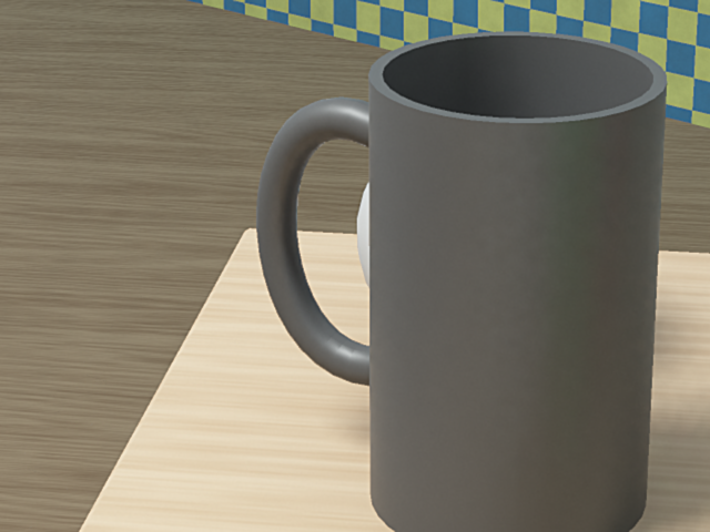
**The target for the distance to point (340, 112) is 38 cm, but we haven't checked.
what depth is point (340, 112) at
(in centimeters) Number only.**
53.1

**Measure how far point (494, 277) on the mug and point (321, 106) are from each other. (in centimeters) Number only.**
7

